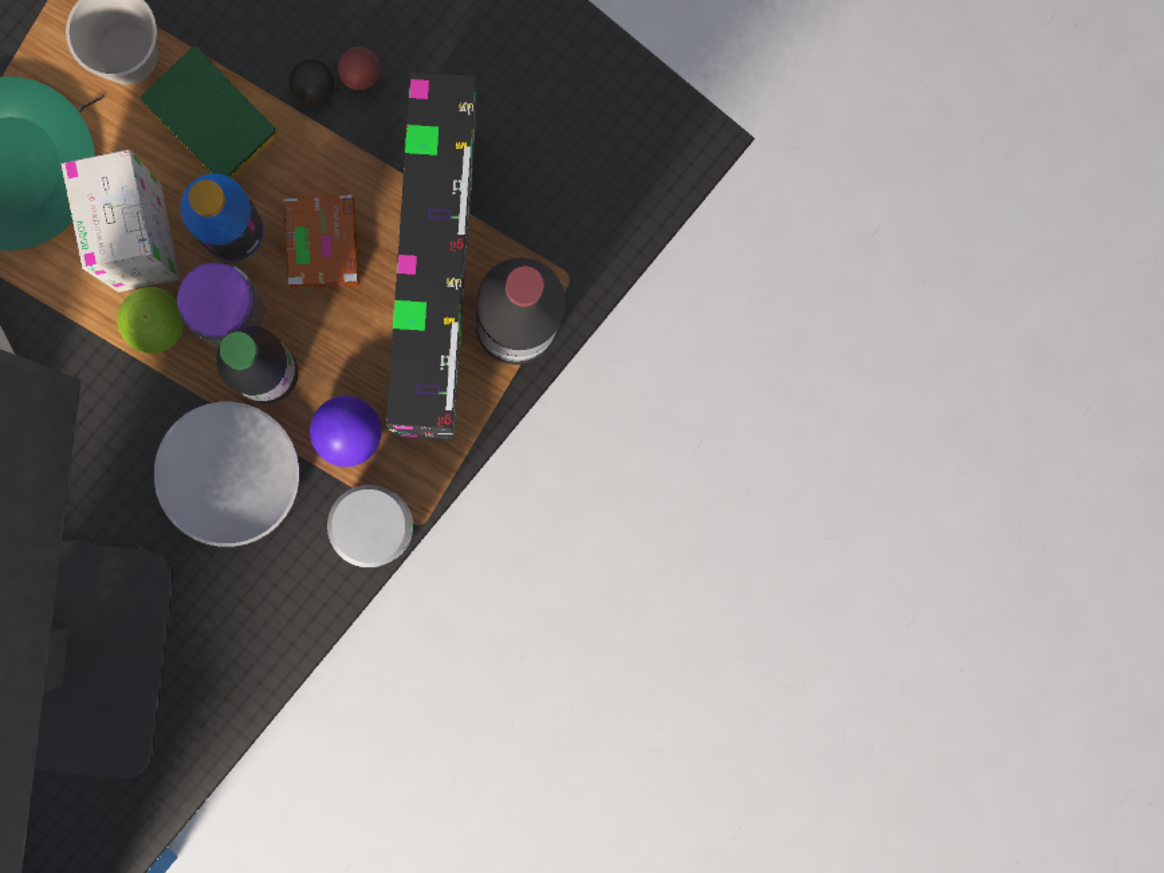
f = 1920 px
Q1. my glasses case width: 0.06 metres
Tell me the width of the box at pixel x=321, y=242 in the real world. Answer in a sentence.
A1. I'd say 0.07 metres.

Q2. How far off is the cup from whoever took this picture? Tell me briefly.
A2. About 1.82 metres from the camera.

